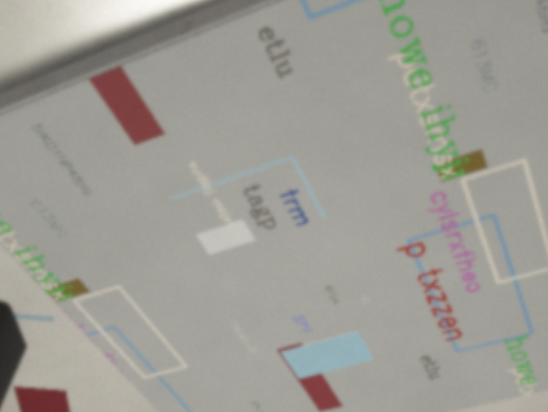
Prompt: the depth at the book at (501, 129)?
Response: 16.3 centimetres

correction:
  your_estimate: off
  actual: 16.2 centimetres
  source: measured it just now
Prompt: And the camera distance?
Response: 16.2 centimetres

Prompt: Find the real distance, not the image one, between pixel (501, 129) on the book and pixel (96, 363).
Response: 16.4 centimetres

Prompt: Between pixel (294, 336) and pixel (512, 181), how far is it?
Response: 8.4 centimetres

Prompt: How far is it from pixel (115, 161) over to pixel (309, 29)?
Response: 6.1 centimetres

